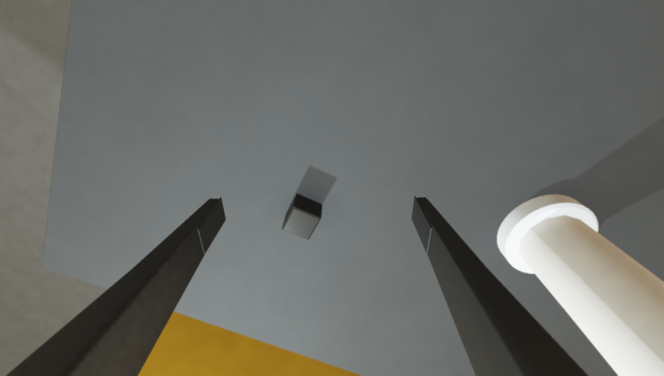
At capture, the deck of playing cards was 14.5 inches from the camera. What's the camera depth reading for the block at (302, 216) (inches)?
10.8
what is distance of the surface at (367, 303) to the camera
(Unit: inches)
14.5
